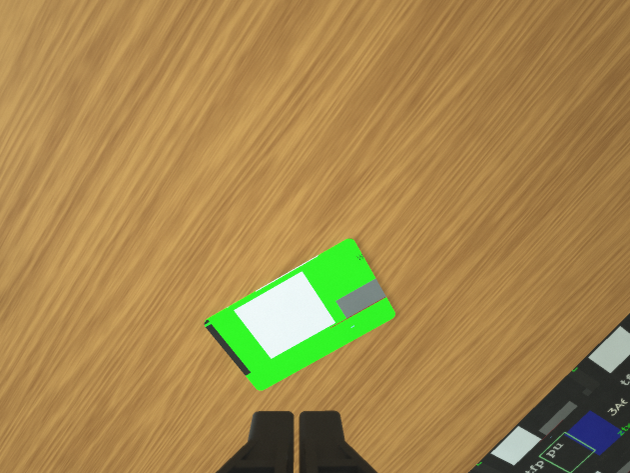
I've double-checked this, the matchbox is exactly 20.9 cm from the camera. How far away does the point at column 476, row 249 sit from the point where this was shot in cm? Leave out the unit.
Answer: 22.1
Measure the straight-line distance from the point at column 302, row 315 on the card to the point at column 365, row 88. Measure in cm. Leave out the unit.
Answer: 11.4
